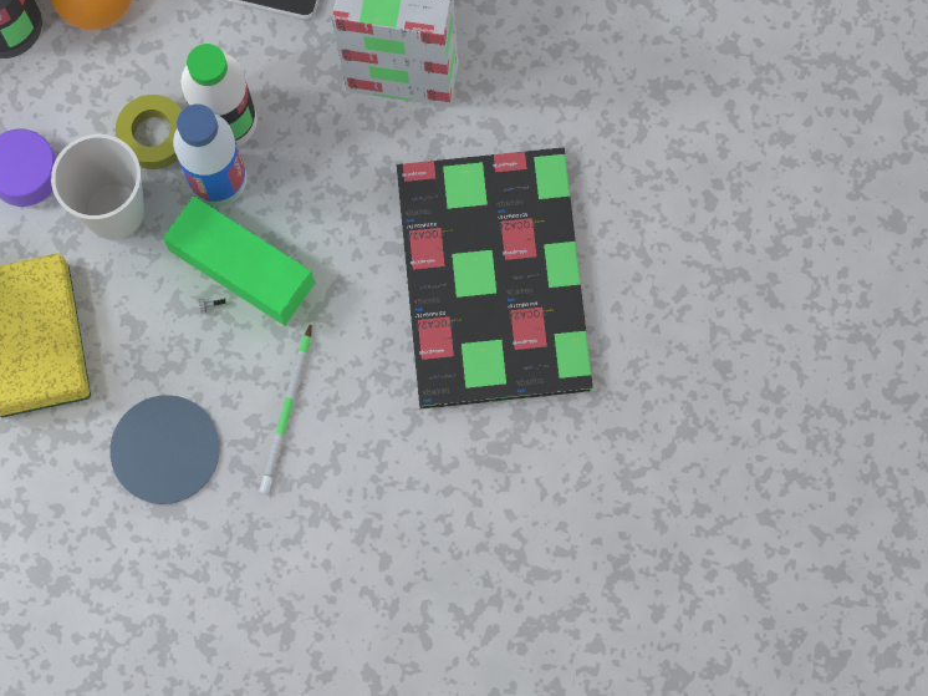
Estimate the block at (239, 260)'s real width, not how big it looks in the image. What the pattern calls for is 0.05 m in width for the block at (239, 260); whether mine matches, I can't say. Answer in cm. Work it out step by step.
Depth ≈ 195.9 cm
Endpoints: (222, 285), (255, 235)
Size in the image = √((255 − 222)² + (285 − 235)²) = 60 px
Focal length ≈ 2490 px
True size = depth × size in the image ÷ focal length = 195.9 × 60 ÷ 2490 = 4.7 cm
